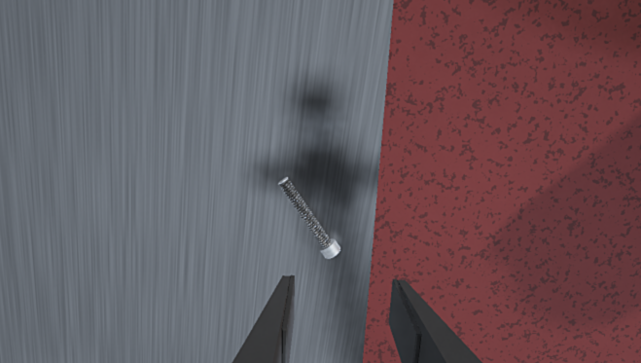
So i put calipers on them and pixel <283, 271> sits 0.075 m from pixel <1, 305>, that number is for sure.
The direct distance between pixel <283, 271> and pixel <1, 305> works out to 0.075 m.
